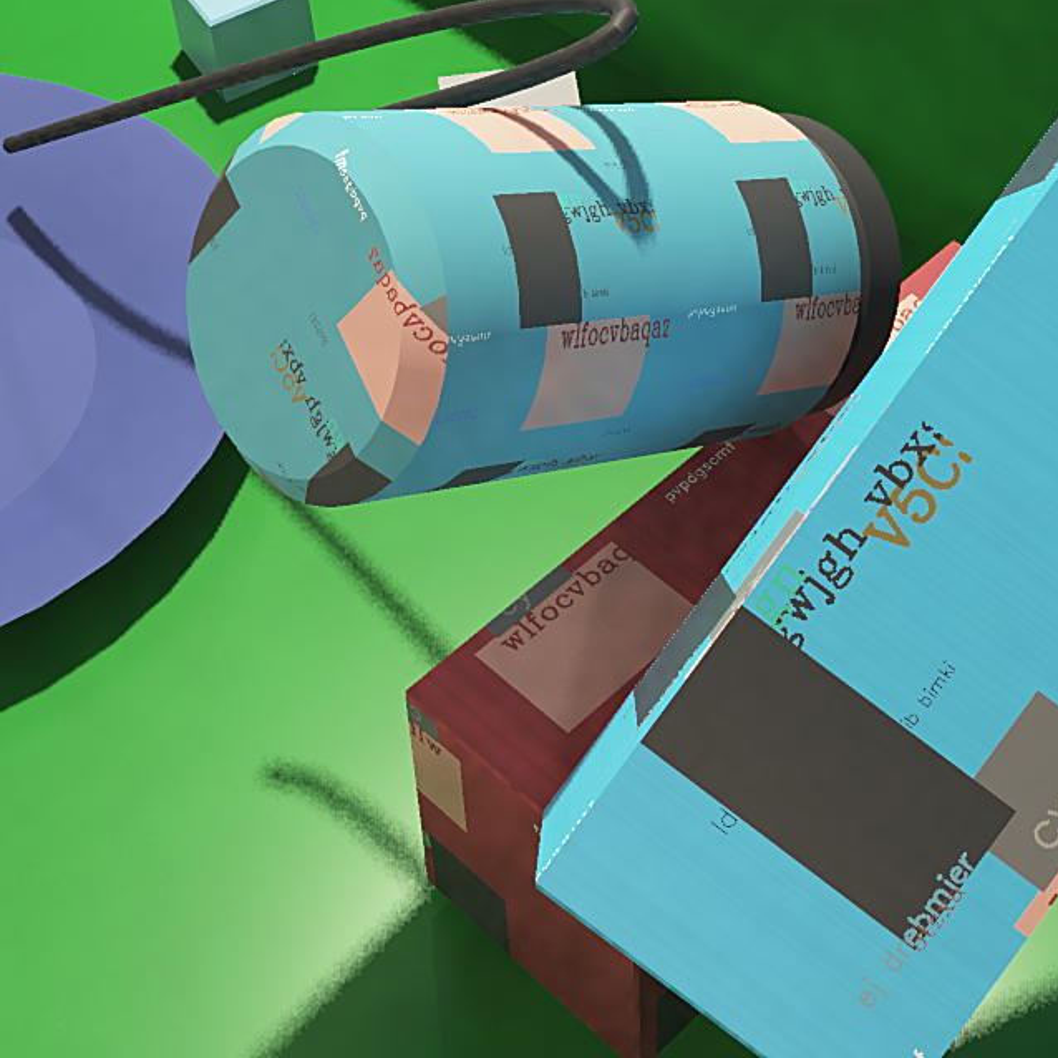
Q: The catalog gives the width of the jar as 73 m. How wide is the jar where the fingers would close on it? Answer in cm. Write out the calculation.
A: 73 m can't be right, so I'll go by the picture.
Depth ≈ 53.0 cm
Edges: (538, 106), (548, 471)
Size in pixels = √((548 - 538)² + (471 - 106)²) = 365 px
Focal length ≈ 2670 px
Real size = depth × size in pixels / focal length = 53.0 × 365 / 2670 = 7.2 cm
